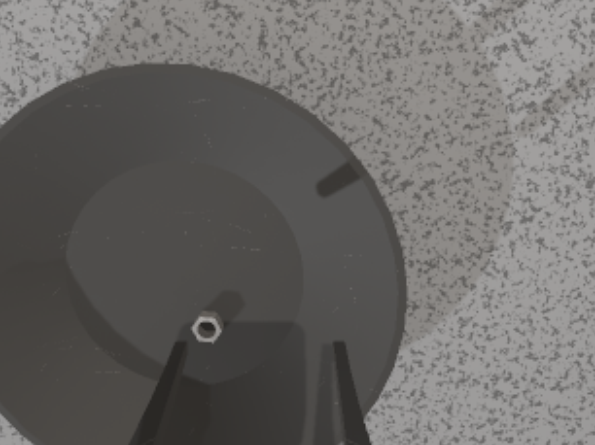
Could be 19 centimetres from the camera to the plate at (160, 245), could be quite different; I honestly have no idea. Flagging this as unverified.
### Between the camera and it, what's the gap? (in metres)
~0.216 meters.

